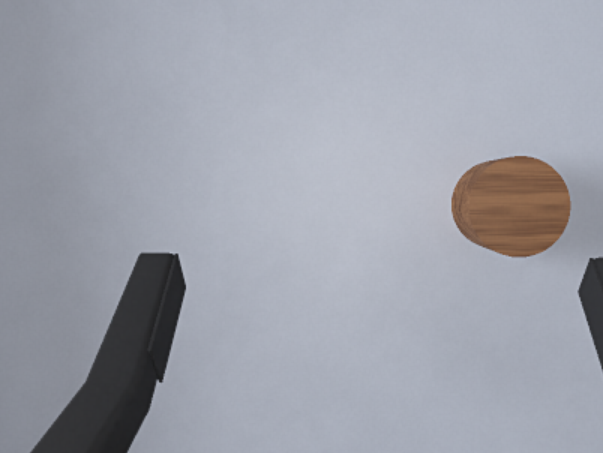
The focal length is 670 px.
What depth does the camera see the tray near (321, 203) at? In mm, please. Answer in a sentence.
The camera is separated from the tray near (321, 203) by 173mm.
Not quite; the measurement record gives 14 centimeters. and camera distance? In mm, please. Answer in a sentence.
The depth of the tray near (321, 203) is 140mm.
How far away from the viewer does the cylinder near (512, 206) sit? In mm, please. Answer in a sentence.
The range from the camera to the cylinder near (512, 206) is 119mm.
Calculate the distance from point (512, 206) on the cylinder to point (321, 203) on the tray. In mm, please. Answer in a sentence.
The segment joining point (512, 206) on the cylinder and point (321, 203) on the tray has a length of 40mm.
